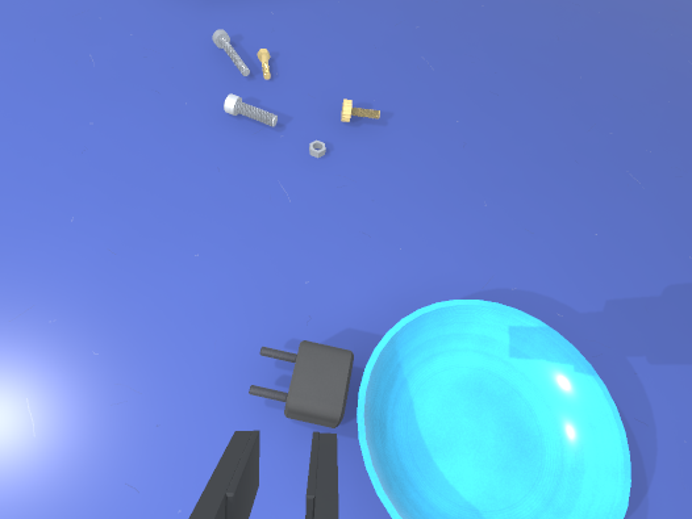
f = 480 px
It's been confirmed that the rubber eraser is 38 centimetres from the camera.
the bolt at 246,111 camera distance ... 31 centimetres
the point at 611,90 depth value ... 39.4 centimetres
